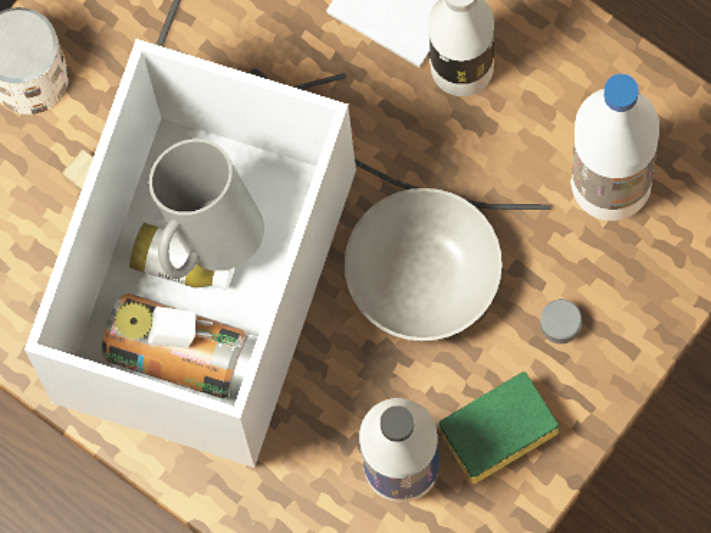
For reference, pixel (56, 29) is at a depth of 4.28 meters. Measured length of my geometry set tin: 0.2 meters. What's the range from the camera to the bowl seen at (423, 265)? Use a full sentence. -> The distance from the camera to the bowl seen at (423, 265) is 4.2 meters.
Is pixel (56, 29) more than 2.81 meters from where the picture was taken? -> yes
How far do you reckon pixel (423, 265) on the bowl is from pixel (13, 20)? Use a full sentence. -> The segment joining pixel (423, 265) on the bowl and pixel (13, 20) has a length of 0.49 meters.
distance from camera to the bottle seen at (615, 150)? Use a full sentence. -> The range from the camera to the bottle seen at (615, 150) is 3.99 meters.
